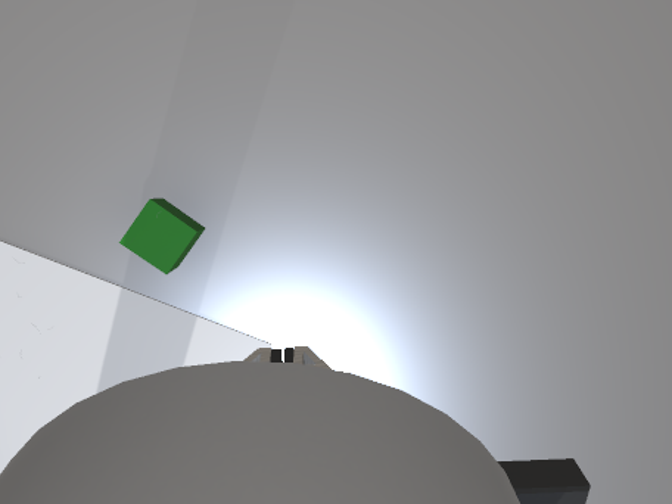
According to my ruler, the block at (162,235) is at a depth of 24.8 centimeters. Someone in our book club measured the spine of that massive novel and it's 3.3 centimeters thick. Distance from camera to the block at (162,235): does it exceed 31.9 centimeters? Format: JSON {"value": false}
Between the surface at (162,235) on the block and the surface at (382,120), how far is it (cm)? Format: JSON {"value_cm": 14.1}
